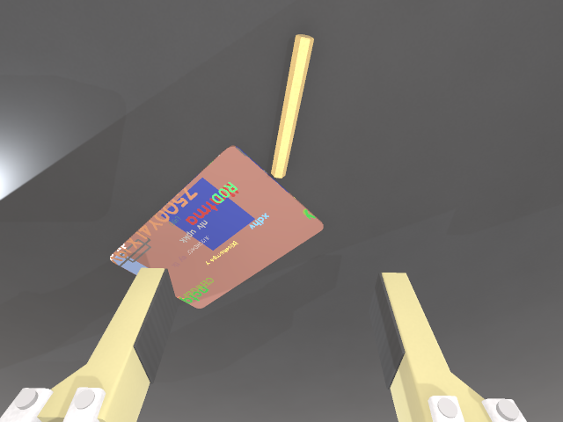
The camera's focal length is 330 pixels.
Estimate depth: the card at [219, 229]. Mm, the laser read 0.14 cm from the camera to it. It looks closer to 0.14m, so I'd double-check that 0.14 cm.
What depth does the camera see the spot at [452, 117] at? Approximately 0.11m.
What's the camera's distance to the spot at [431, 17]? Approximately 0.09m.
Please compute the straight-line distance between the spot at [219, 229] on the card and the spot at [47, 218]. Approximately 0.07m.
